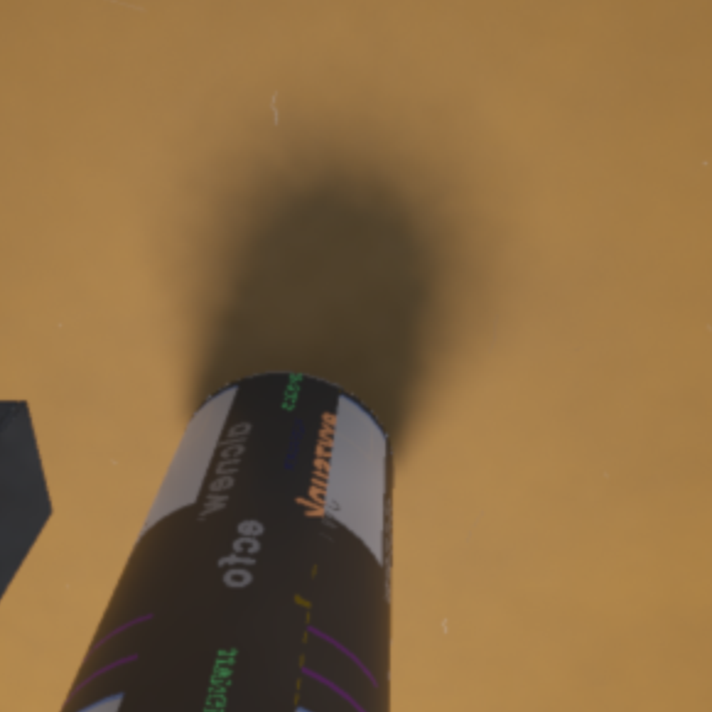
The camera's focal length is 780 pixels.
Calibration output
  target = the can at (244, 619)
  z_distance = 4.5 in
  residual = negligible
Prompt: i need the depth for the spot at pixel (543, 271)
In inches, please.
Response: 6.4 in from the camera.

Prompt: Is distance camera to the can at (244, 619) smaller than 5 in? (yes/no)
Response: Yes.

